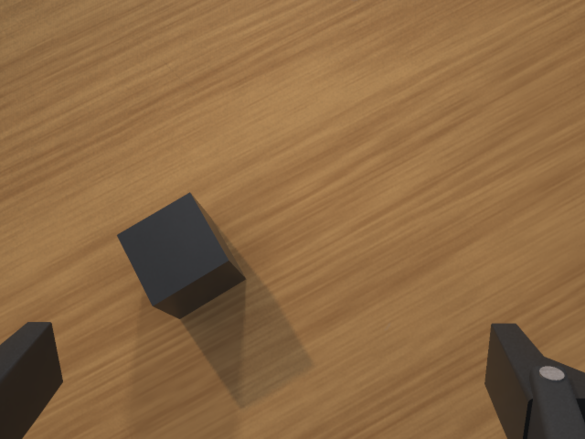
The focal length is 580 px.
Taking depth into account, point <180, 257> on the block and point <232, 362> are 44 millimeters apart.
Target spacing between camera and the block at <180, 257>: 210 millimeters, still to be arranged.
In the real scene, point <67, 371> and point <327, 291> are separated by 99 millimeters, point to point.
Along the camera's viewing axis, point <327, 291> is 212 millimeters out.
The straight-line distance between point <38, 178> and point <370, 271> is 140 millimeters.
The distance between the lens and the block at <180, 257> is 193 millimeters.
